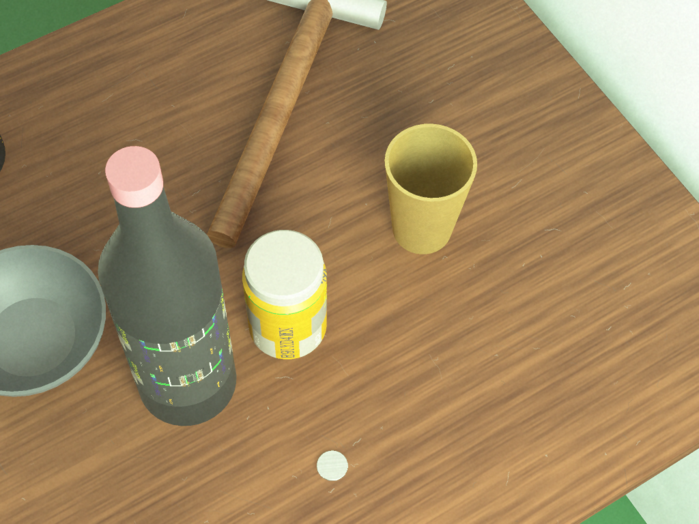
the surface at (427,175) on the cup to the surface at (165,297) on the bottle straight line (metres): 0.307
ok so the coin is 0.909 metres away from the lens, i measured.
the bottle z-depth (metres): 0.751
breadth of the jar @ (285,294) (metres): 0.059
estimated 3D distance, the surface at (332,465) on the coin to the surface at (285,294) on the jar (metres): 0.142
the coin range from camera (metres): 0.909
